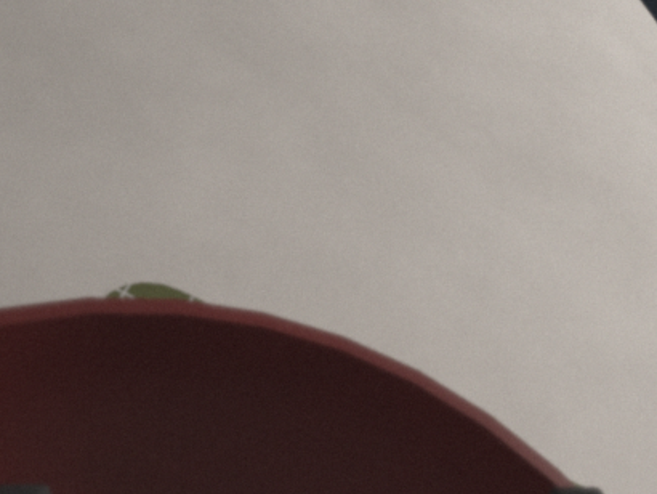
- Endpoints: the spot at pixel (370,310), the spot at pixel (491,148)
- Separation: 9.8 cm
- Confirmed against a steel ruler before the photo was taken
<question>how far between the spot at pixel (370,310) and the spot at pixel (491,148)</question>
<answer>9.8 cm.</answer>
